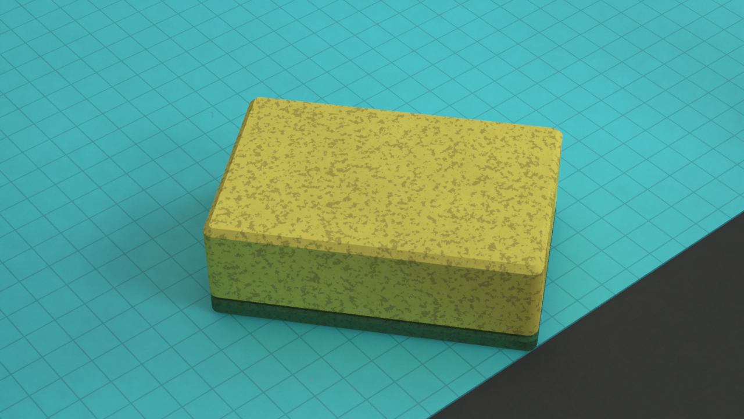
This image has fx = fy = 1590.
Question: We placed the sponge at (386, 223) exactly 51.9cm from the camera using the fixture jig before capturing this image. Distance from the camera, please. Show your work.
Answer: Distance from the camera = 51.9 cm (from the question)
There's nothing to calculate: the depth is 51.9 cm.
